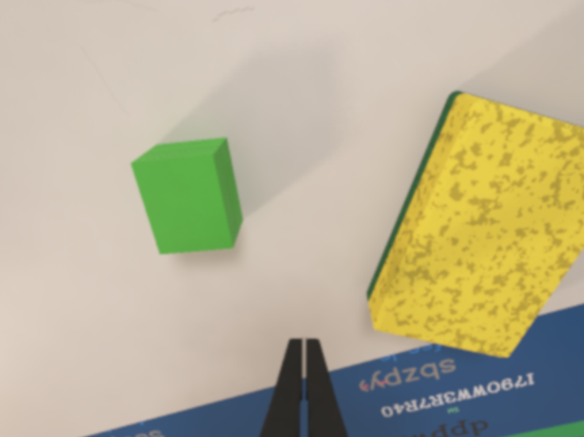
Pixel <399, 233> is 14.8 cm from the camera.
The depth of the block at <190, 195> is 12.9 cm.
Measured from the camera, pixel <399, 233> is 14.8 cm away.
